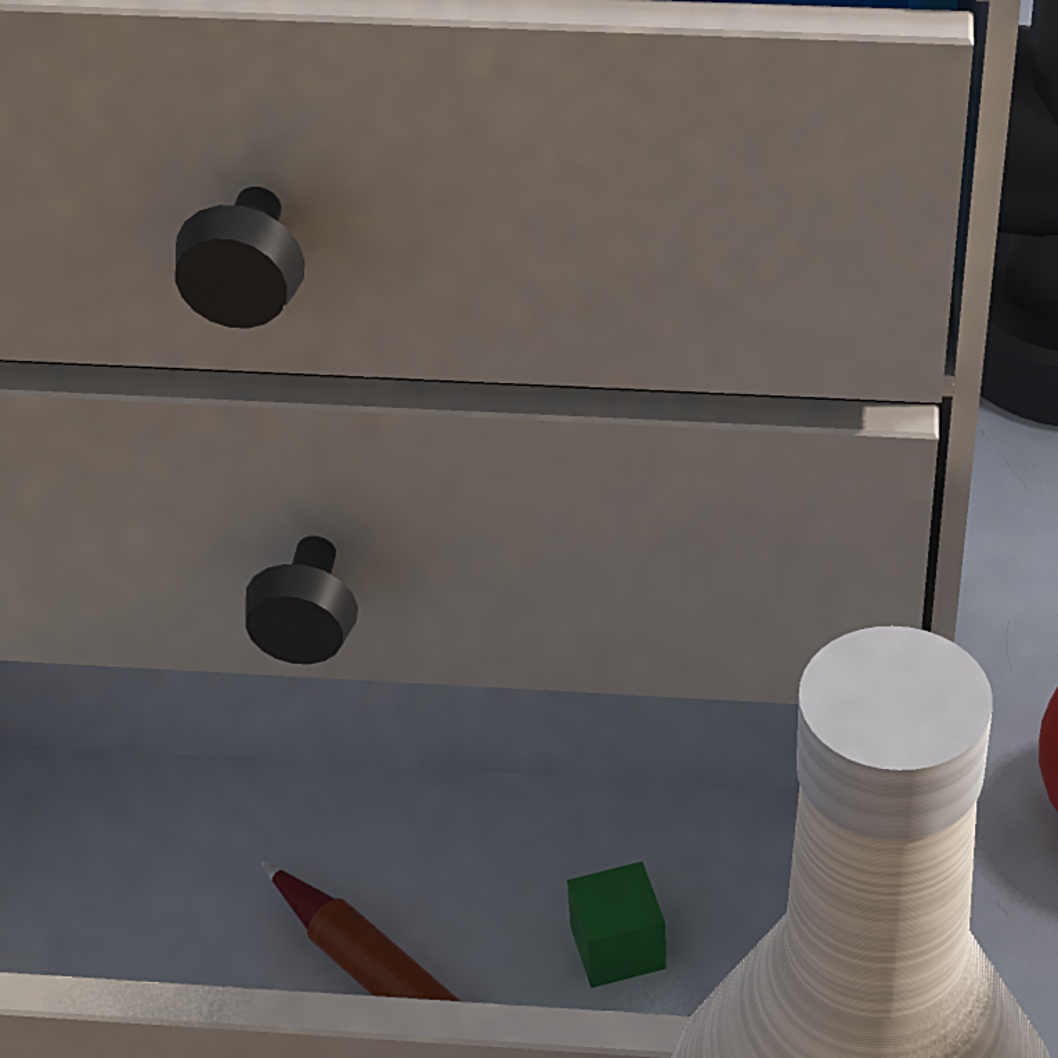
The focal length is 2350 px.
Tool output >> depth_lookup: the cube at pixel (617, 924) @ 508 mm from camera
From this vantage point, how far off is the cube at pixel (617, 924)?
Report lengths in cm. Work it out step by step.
Distance: about 50.8 cm (given)
No estimate is needed, so the answer is 50.8 cm.
